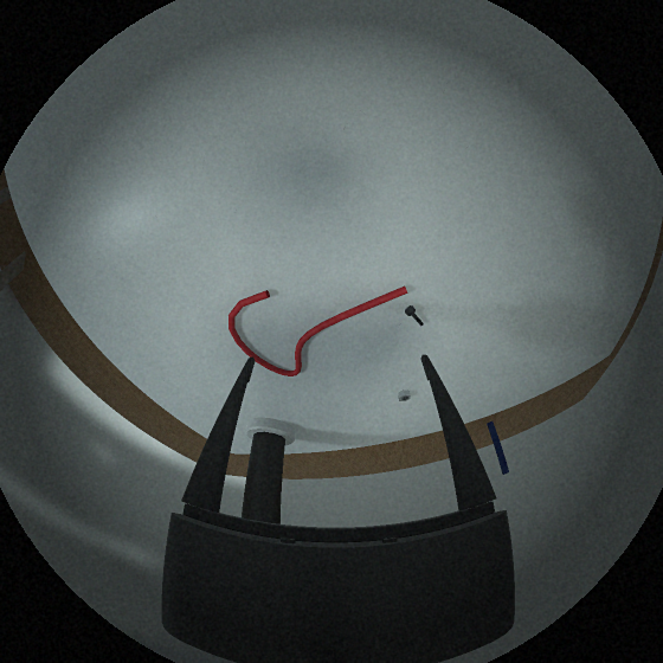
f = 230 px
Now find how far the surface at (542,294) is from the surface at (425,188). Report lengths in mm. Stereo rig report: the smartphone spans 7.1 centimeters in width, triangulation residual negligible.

196 mm

